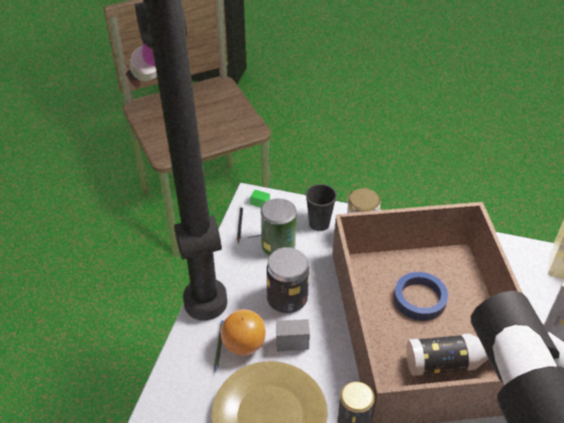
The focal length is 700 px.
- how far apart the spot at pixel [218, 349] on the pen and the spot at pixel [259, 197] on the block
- 0.39 m
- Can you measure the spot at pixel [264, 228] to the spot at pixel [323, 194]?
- 0.17 m
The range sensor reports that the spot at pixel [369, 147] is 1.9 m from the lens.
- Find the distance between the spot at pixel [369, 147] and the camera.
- 1.9 m
